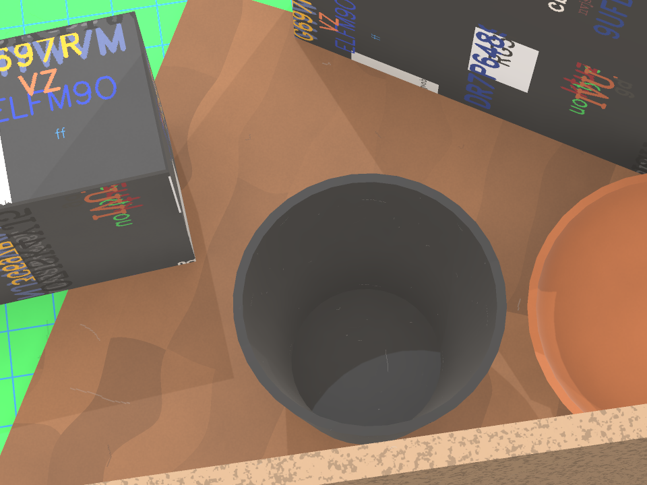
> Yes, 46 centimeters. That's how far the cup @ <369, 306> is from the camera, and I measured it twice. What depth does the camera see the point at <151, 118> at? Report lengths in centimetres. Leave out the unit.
40
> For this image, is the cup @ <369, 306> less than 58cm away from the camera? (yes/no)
yes
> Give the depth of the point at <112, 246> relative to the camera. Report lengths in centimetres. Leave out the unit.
43.8
